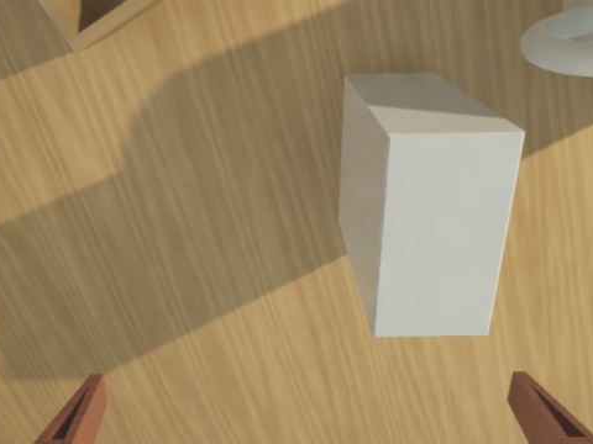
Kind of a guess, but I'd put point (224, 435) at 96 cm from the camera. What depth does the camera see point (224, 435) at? 32.9 cm
